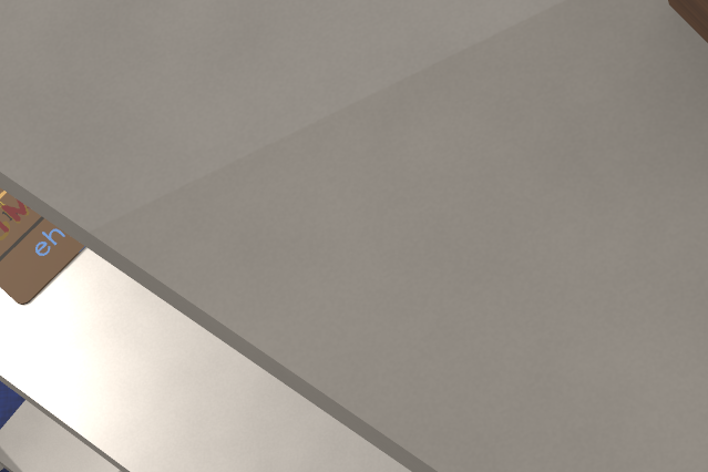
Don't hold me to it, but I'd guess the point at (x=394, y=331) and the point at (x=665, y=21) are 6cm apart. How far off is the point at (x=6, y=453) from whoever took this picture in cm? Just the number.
103
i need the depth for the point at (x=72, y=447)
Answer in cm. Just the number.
102
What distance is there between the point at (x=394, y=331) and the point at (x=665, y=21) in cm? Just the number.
7
